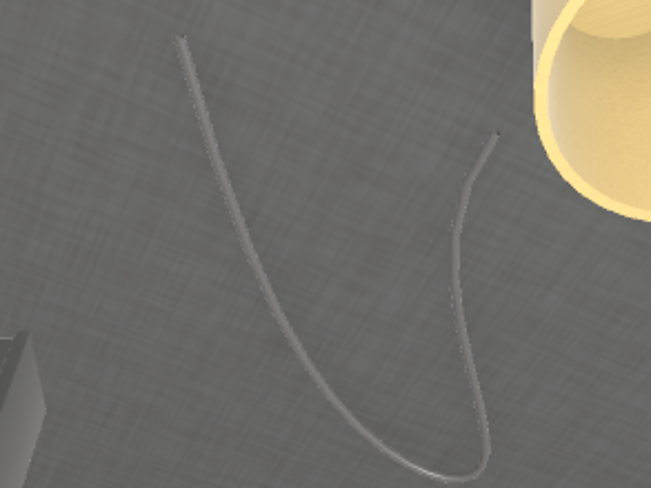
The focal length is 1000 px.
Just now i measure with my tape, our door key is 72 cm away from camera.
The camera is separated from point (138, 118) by 33.2 cm.
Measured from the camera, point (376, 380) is 40.1 cm away.
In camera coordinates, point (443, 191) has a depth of 34.8 cm.
